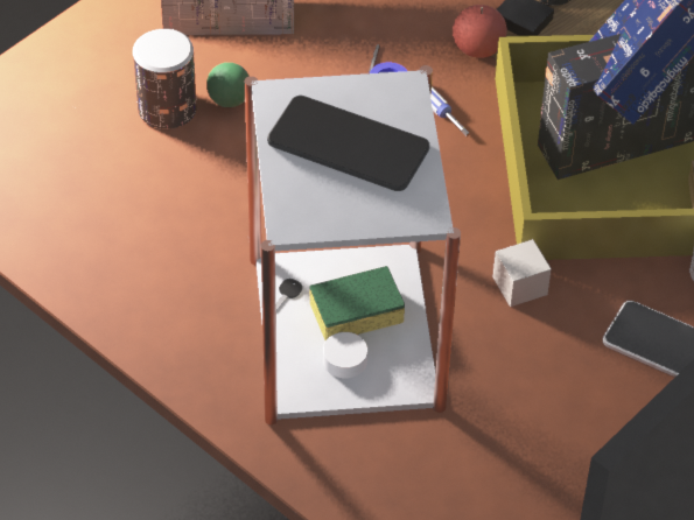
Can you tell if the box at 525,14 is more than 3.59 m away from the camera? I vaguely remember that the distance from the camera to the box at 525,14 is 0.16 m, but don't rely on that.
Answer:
Nope
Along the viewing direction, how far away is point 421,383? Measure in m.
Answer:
Approx. 2.5 m
